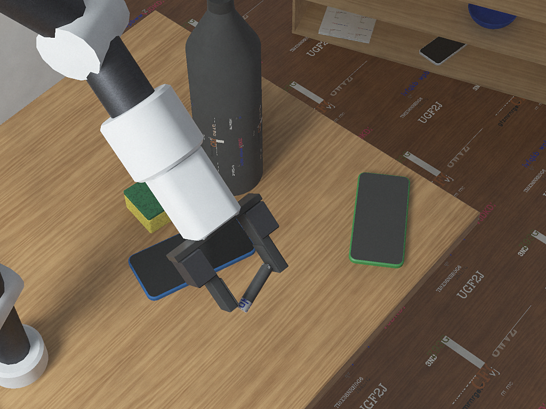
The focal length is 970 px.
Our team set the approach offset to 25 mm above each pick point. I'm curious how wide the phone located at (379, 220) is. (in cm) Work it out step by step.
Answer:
Depth ≈ 125.0 cm
Edge pixels: (353, 217), (406, 223)
Size in the image = √((406 − 353)² + (223 − 217)²) = 53 px
Actual size = depth × size in the image ÷ focal length = 125.0 × 53 ÷ 970 = 6.8 cm
